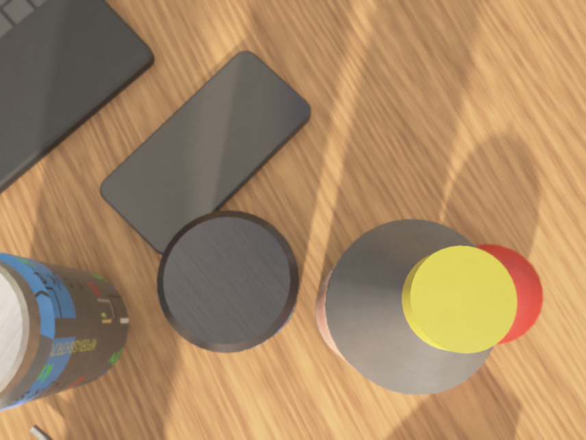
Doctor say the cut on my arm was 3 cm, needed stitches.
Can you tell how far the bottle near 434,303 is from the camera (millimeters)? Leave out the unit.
157
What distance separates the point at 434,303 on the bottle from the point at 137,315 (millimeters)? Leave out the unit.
263
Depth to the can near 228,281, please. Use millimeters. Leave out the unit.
255
